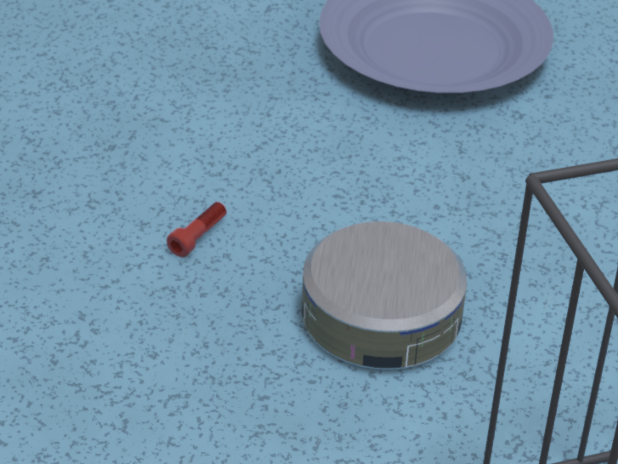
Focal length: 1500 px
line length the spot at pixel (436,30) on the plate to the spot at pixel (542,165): 15.3 cm
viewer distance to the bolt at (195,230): 83.4 cm
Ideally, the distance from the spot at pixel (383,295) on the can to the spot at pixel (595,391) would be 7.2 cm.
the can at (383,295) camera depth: 76.2 cm
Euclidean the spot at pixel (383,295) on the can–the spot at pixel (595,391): 12.5 cm
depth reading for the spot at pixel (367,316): 75 cm
